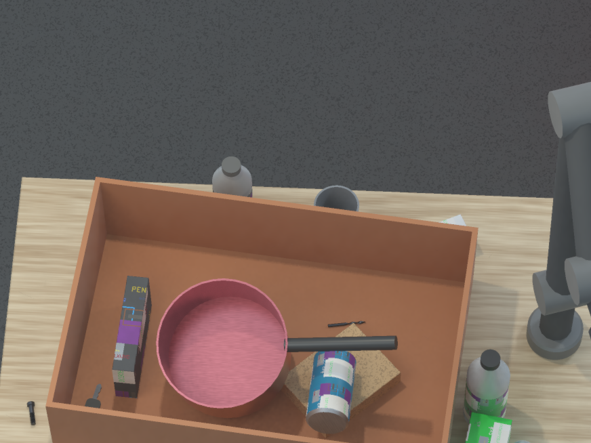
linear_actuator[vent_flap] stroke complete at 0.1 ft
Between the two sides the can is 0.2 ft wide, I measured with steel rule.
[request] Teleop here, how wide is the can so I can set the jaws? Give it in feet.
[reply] 0.2 ft
